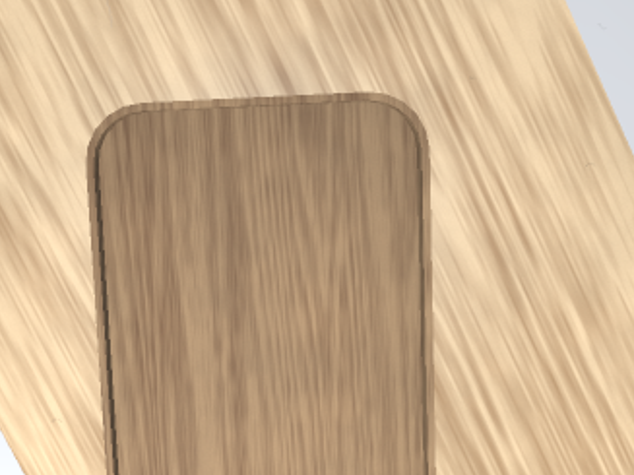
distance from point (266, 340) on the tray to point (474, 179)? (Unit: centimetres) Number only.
13.5
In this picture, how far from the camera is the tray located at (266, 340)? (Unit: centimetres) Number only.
44
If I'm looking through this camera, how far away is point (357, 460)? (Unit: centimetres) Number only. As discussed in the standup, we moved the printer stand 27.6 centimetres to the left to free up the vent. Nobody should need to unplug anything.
44.9
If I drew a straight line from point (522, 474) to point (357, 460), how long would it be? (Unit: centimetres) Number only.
8.9
